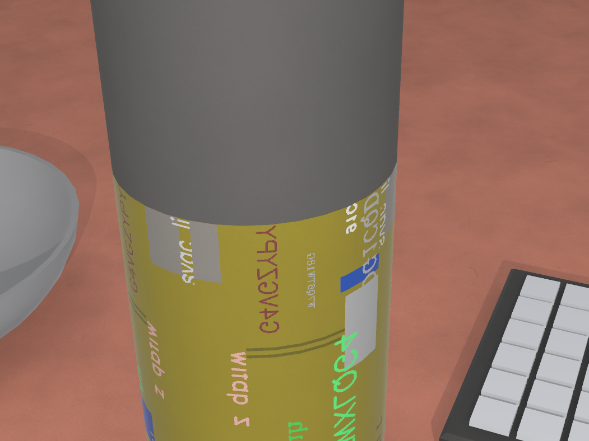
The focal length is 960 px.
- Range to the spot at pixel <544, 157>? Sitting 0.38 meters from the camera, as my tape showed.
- 0.38 meters.
